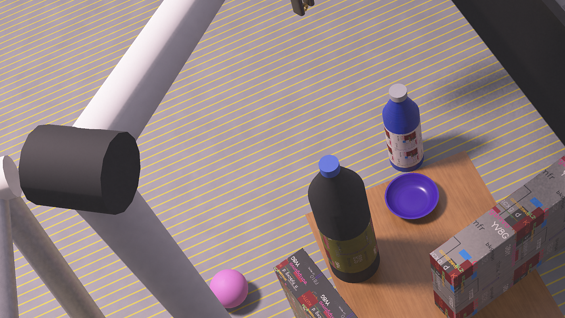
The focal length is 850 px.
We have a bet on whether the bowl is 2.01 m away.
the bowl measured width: 0.1 m
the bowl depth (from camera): 1.53 m
